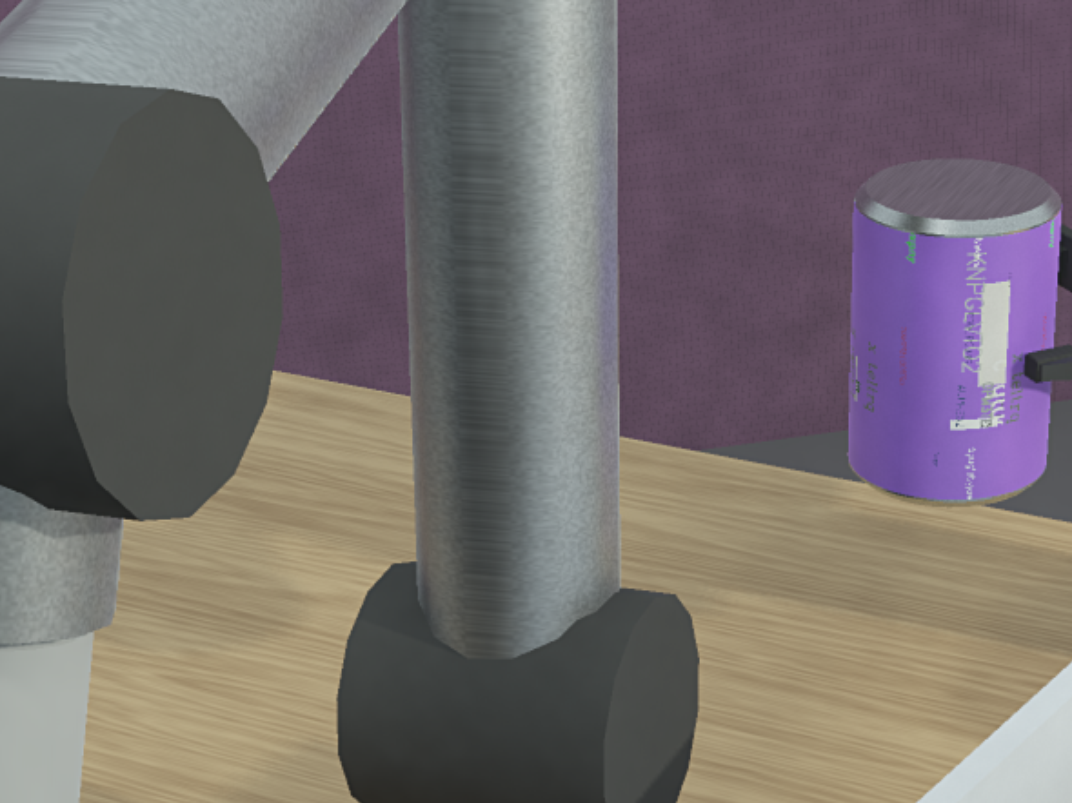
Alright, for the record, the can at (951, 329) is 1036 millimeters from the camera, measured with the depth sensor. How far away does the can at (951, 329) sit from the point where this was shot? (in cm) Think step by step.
Depth ≈ 103.6 cm (from the question)
So the depth is 103.6 cm.
